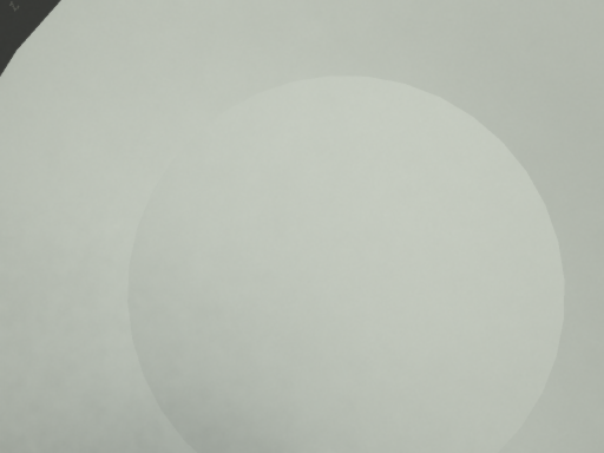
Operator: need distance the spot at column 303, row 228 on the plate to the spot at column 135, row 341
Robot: 6.4 cm
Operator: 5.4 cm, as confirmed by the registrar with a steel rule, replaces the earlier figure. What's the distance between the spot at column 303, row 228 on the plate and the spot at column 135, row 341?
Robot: 5.4 cm
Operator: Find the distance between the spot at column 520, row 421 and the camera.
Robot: 13.4 cm
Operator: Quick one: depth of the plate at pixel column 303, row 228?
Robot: 13.8 cm
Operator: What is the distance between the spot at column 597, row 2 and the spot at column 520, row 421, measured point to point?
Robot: 10.4 cm
